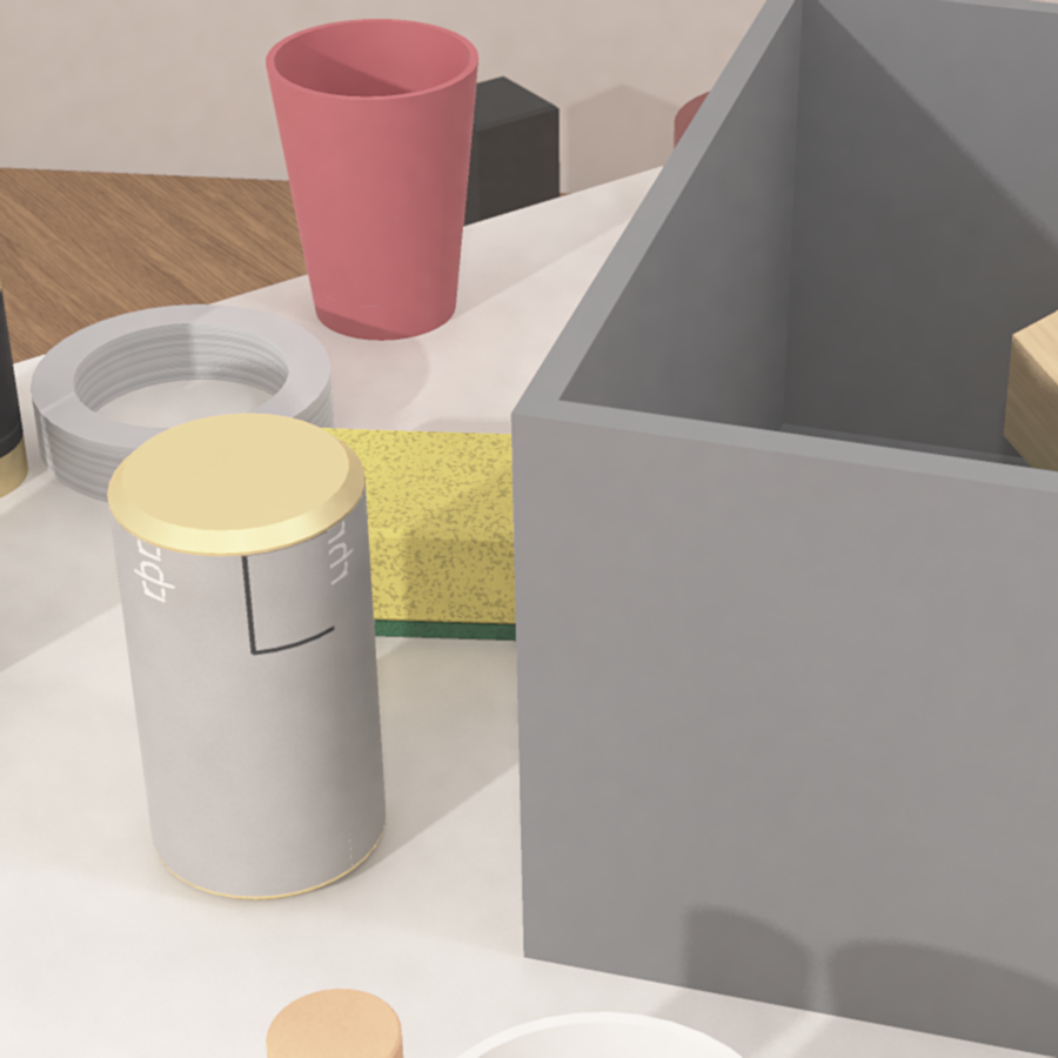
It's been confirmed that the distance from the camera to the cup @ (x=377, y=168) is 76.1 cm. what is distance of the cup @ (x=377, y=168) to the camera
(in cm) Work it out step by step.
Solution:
Distance = 76.1 cm (given)
So the depth is 76.1 cm.
